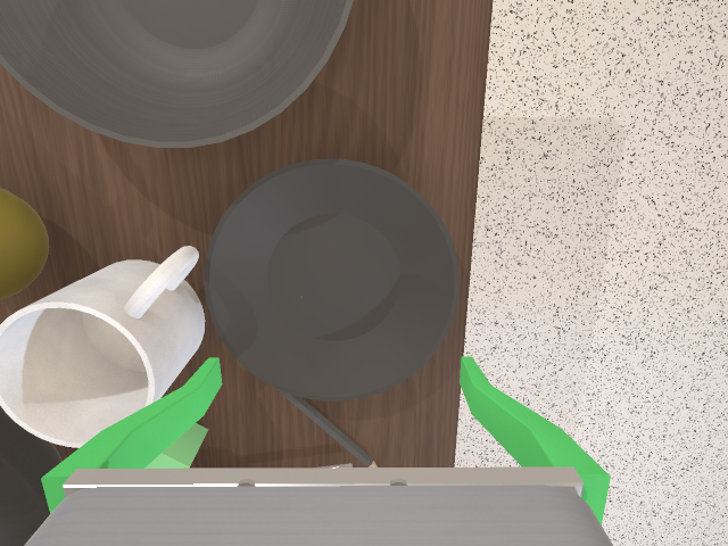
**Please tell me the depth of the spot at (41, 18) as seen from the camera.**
Approximately 22 centimetres.

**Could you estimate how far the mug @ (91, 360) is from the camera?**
Approximately 28.4 centimetres.

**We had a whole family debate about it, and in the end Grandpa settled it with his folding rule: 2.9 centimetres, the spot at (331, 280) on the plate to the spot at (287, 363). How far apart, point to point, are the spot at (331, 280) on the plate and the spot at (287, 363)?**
2.9 centimetres.

